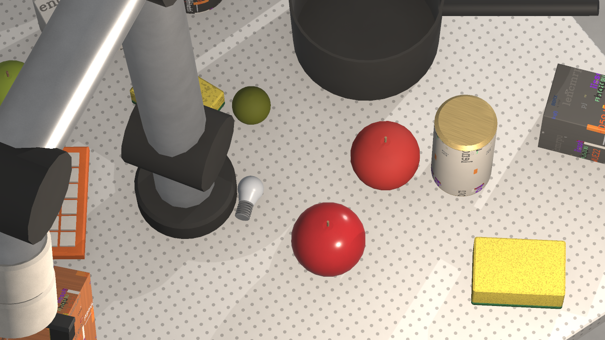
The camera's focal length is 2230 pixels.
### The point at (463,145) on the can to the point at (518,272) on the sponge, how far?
Approximately 0.15 m.

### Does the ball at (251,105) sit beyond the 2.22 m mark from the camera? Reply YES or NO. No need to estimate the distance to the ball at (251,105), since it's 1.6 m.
NO.

